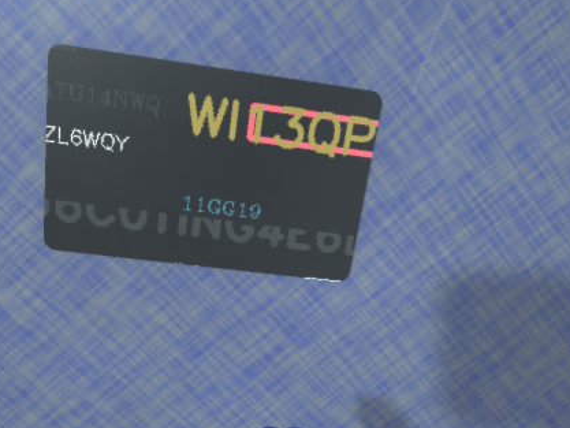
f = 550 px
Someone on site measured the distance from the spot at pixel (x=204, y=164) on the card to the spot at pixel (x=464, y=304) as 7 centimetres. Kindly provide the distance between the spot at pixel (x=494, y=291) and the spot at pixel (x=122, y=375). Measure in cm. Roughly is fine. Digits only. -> 9
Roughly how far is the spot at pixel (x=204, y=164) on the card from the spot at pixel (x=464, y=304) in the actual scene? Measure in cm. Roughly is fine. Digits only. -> 7
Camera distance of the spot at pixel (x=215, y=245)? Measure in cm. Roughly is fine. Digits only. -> 12
